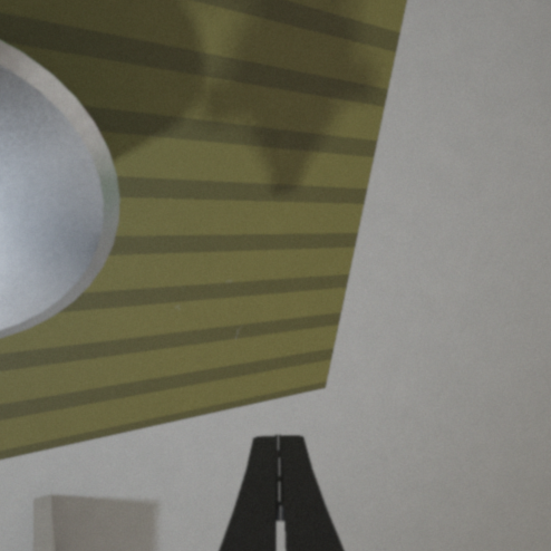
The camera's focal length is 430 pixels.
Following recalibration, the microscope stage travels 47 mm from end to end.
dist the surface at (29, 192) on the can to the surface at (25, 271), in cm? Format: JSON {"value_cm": 1.8}
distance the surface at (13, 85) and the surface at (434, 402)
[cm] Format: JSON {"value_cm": 213.6}
